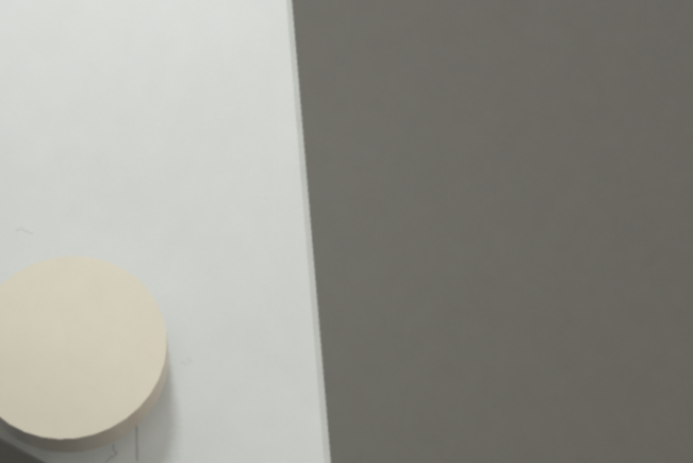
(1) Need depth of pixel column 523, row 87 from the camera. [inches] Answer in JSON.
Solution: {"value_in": 58.1}
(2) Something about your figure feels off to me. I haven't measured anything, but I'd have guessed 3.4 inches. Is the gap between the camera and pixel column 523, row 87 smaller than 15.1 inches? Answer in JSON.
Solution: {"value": false}
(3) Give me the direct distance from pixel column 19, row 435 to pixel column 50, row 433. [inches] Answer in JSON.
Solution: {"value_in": 0.5}
